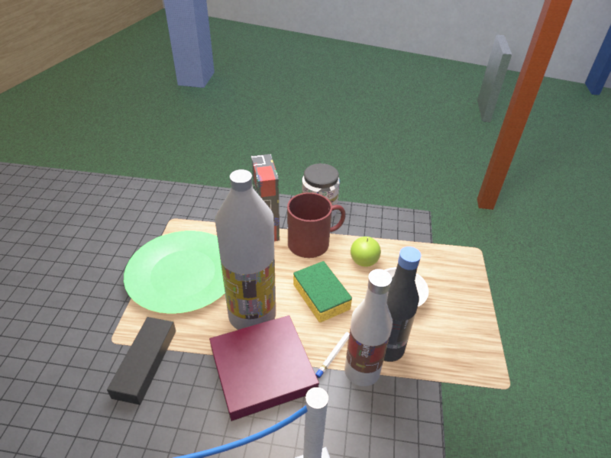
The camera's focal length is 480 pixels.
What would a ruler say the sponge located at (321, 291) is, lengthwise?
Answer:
11 cm
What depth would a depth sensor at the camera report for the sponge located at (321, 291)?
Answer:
88 cm
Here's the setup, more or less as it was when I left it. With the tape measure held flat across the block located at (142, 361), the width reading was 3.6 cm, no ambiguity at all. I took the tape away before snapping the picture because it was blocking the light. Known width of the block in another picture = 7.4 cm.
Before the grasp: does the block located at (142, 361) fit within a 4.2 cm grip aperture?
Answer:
yes
